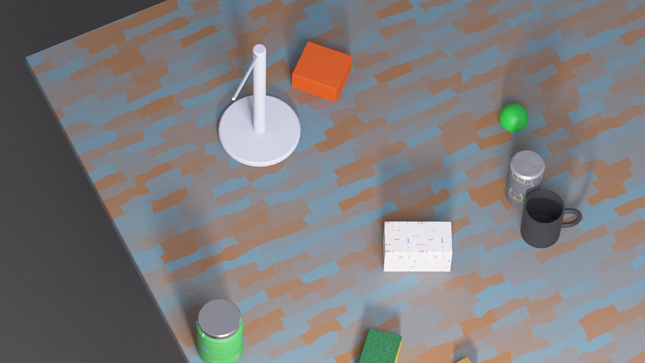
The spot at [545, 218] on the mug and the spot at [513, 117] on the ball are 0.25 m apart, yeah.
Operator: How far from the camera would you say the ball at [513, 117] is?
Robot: 6.3 m
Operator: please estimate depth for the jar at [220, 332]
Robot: 5.9 m
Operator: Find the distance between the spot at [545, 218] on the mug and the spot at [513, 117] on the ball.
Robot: 0.25 m
